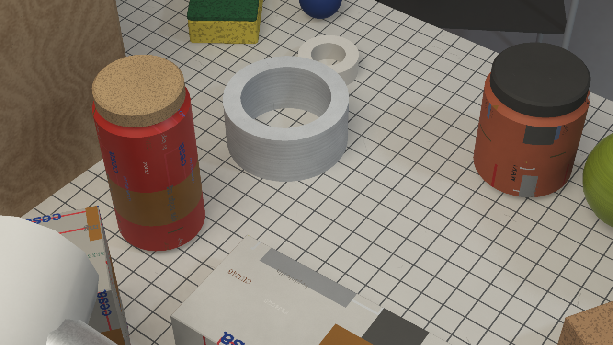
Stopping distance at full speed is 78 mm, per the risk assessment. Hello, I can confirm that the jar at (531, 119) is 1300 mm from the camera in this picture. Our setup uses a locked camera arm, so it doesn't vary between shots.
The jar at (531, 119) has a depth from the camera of 1300 mm.
